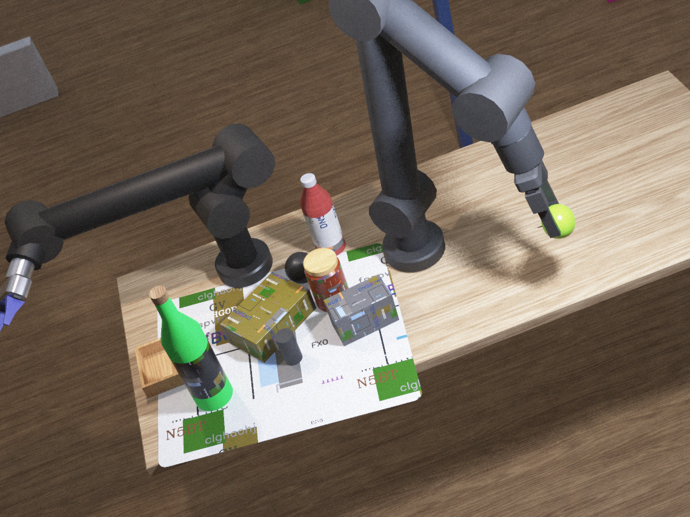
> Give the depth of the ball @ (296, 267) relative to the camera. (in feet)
Approx. 6.3 feet
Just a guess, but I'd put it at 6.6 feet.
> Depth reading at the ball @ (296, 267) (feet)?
Approx. 6.3 feet
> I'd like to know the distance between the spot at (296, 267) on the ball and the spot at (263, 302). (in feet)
Approx. 0.3 feet
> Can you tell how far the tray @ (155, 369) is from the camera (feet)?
Approx. 6.2 feet
